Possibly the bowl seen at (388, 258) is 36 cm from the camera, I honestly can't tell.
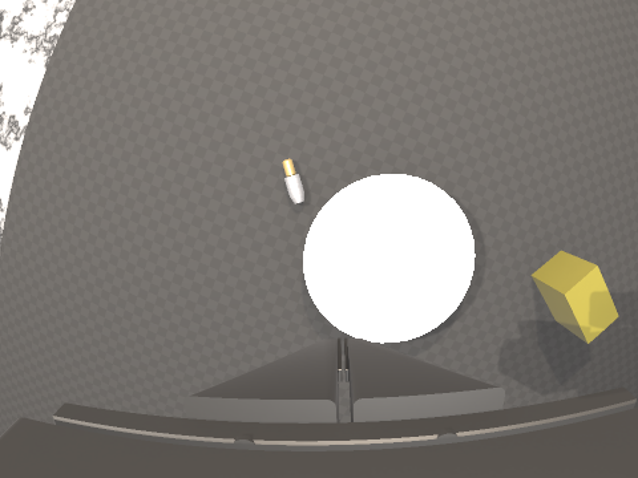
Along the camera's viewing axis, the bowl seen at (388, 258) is 35 cm out.
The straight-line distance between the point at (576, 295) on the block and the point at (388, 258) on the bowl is 17 cm.
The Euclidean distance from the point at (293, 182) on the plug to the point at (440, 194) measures 12 cm.
